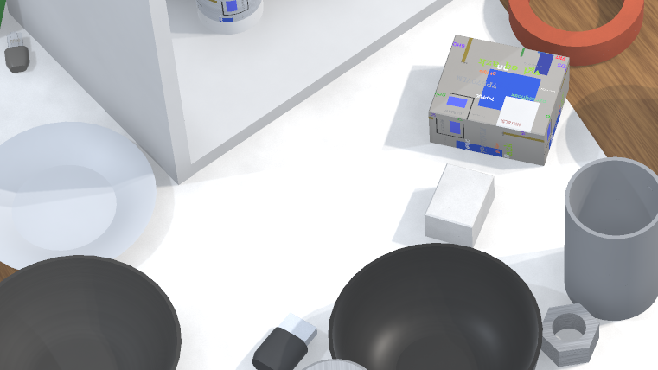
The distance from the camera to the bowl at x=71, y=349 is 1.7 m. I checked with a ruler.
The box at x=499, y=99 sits 1.7 m from the camera.
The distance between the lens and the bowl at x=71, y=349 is 1.7 m.
